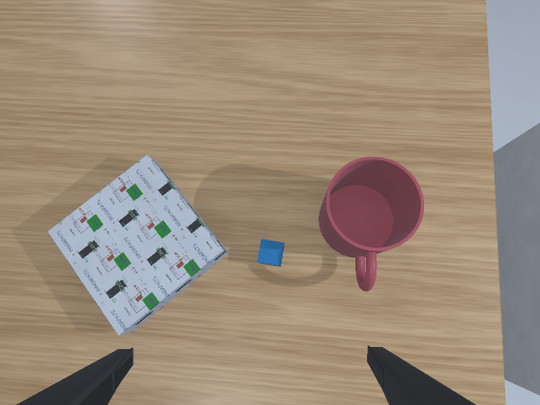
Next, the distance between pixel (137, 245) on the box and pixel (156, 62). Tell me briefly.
Looks like 251 millimetres.
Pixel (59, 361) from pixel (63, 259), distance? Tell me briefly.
Estimated: 115 millimetres.
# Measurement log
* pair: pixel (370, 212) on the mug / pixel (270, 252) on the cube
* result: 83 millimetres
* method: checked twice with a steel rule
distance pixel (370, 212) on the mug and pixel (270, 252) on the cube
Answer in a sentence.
It comes to 83 millimetres.
